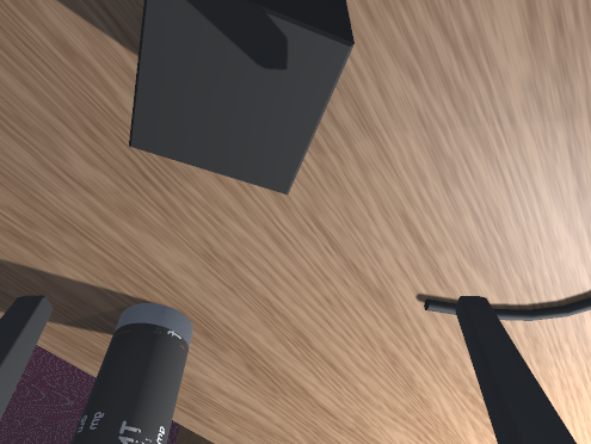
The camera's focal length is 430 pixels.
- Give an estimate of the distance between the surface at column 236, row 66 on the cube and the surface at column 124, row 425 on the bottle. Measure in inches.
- 7.2 in
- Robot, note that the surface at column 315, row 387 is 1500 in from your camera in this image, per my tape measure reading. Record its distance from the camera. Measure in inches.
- About 12.9 in, going by the photo. Is 1500 in a typo?
